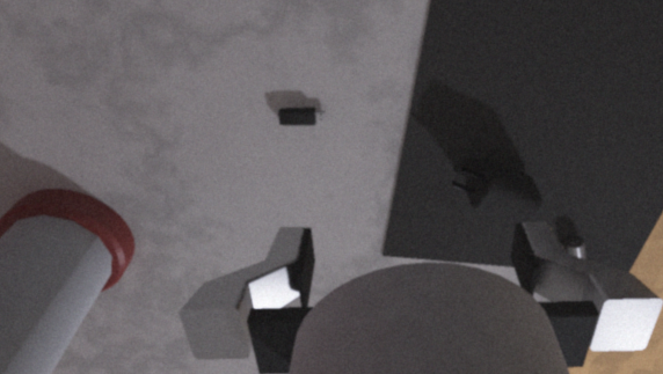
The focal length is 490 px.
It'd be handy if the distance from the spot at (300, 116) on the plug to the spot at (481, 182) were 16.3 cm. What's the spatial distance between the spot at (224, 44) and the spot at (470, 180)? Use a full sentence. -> Measured point to point, the spot at (224, 44) and the spot at (470, 180) are 18.8 cm apart.
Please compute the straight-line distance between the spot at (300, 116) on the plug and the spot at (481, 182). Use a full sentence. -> A string stretched from the spot at (300, 116) on the plug to the spot at (481, 182) would measure 13 cm.
